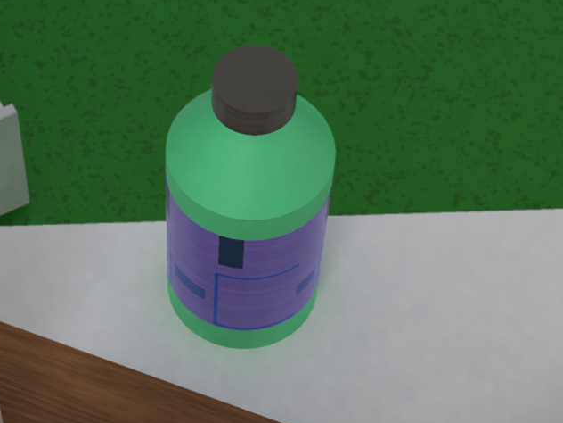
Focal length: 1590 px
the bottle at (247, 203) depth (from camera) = 57 cm
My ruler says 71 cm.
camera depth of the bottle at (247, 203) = 71 cm
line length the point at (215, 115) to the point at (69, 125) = 144 cm
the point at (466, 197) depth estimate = 209 cm
